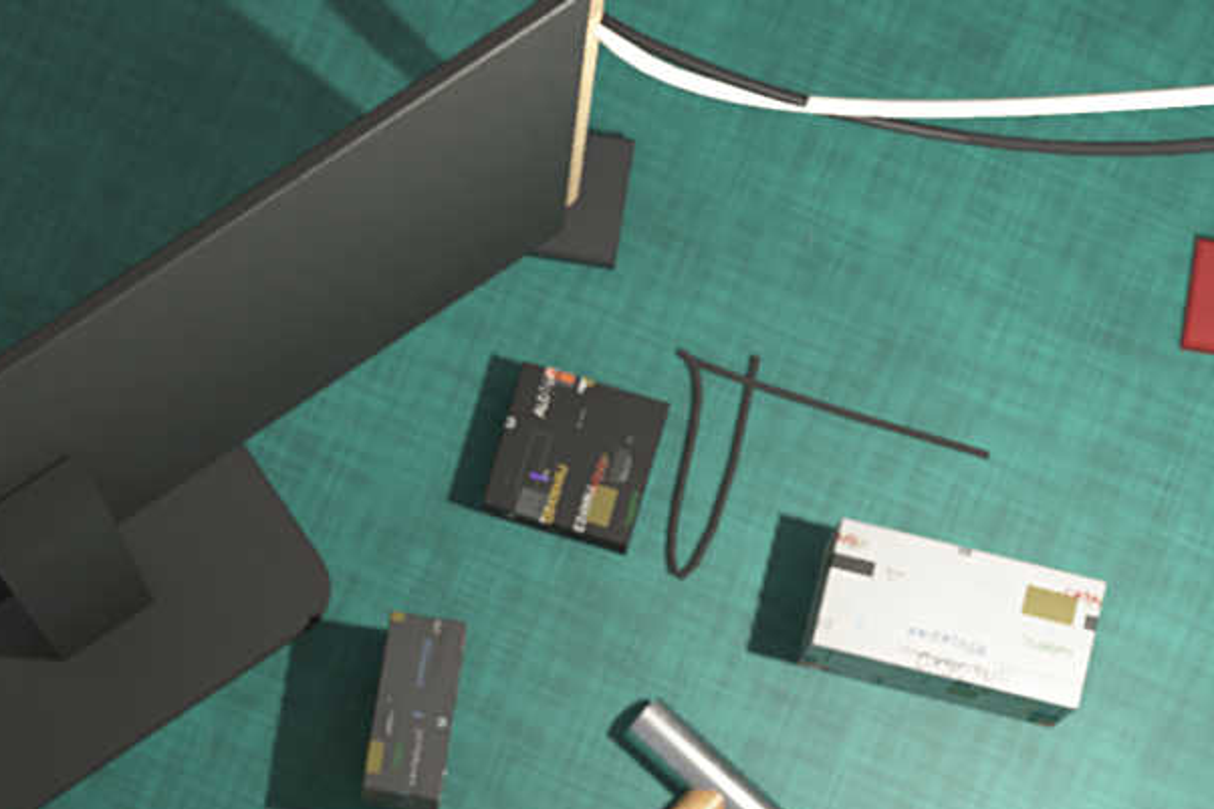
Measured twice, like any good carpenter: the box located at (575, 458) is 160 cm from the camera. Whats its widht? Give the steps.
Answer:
Distance ≈ 160.0 cm, as given
Opposite edges: (502, 436), (647, 479)
Span in pixels = √((647 − 502)² + (479 − 436)²) = 151 px
Focal length ≈ 3610 px
Real span = distance × span in pixels / focal length = 160.0 × 151 / 3610 = 6.7 cm
